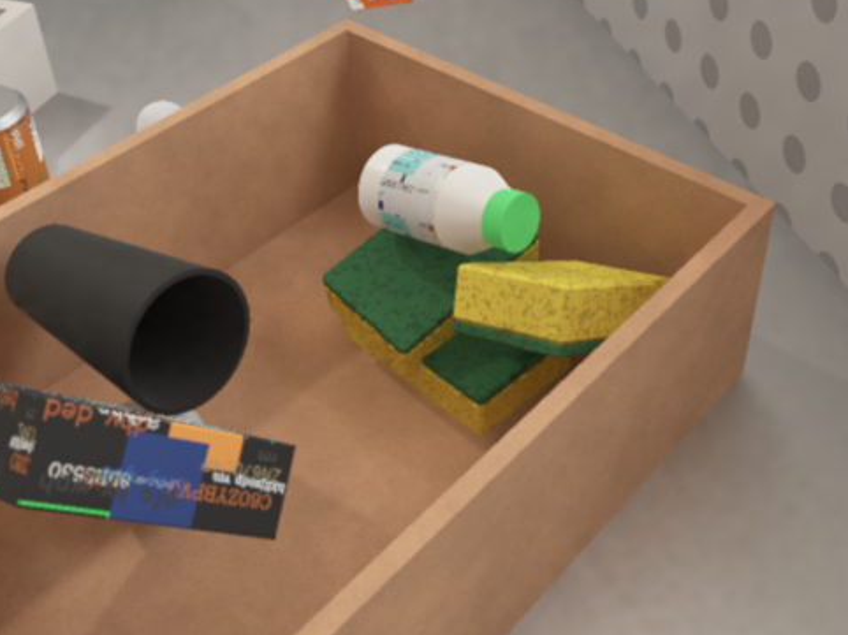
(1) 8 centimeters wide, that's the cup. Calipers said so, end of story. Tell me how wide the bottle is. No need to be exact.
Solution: 6 centimeters
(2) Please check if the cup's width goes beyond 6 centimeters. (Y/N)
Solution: Y
